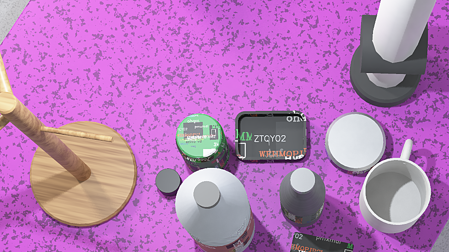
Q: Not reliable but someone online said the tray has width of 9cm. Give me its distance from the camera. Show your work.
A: True size ≈ 10.1 cm
Edge pixels: (234, 136), (305, 136)
Size in the image = 305 - 234 = 71 px
Focal length ≈ 1150 px
Depth = focal length * true size / size in the image = 1150 * 10.1 / 71 = 163.6 cm
